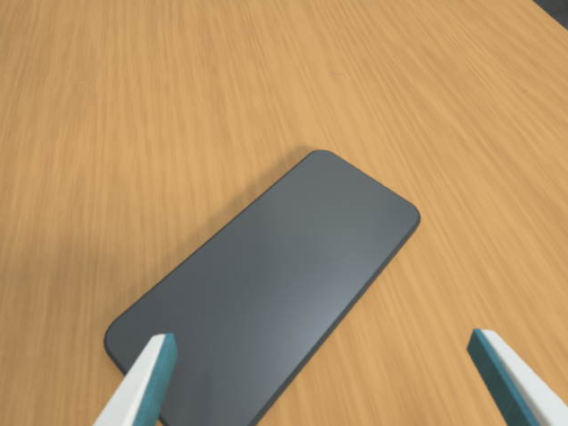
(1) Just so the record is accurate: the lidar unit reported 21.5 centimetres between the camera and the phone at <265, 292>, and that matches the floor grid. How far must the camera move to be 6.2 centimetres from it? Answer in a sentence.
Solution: That would be 15.3 centimetres.
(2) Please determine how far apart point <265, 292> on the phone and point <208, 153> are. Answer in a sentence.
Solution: As the crow flies, point <265, 292> on the phone to point <208, 153> is 13.5 centimetres.
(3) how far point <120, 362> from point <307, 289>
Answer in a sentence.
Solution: Going straight from point <120, 362> to point <307, 289> covers 11.2 centimetres.
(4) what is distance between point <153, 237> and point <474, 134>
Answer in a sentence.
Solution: The direct distance between point <153, 237> and point <474, 134> works out to 27.7 centimetres.
